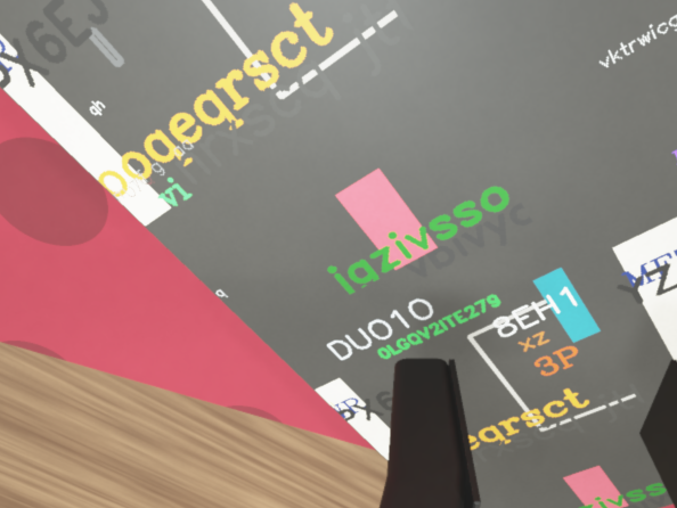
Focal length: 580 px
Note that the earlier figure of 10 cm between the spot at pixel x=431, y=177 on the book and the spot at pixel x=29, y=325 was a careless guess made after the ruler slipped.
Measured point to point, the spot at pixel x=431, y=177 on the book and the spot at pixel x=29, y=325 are 11 cm apart.
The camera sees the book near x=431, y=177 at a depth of 10 cm.
